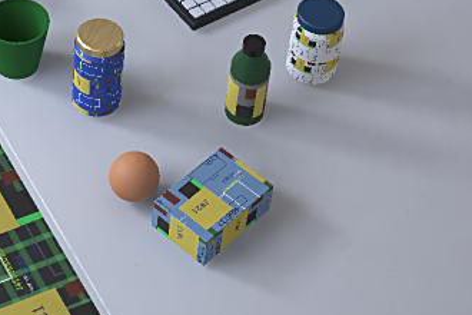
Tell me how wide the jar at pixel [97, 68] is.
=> ~6 cm
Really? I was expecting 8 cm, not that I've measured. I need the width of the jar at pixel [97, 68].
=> ~6 cm
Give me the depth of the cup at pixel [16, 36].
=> ~235 cm
